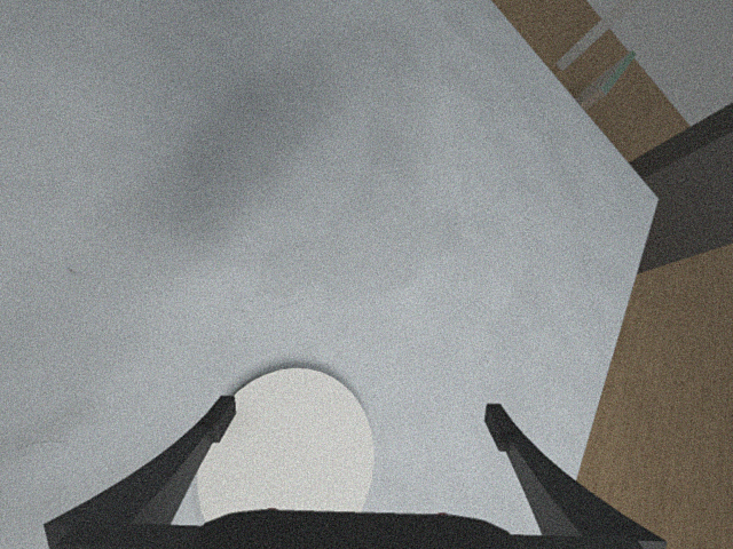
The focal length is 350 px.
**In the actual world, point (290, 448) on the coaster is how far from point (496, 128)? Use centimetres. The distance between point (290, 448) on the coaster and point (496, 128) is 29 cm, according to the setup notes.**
29 cm

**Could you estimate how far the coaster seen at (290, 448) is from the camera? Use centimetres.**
14 cm

